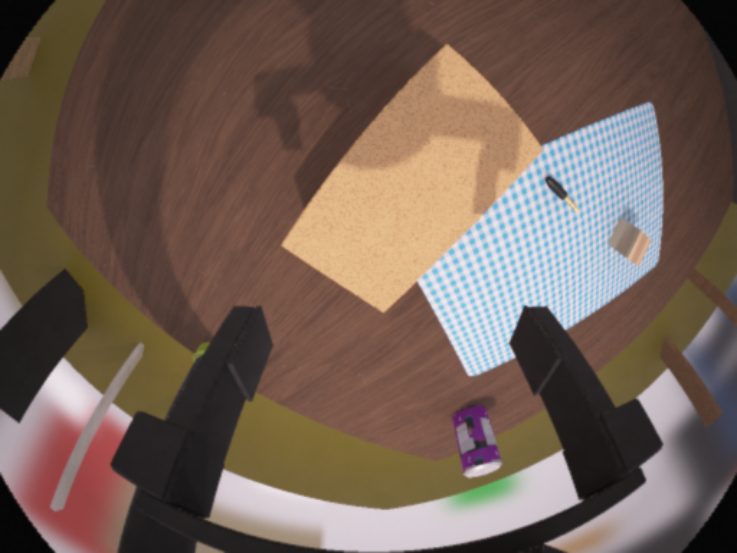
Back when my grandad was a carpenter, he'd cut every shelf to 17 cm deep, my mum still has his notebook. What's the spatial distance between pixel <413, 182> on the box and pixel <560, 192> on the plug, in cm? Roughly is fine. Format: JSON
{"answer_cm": 17}
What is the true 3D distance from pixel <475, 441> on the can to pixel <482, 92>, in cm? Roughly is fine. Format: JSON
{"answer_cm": 44}
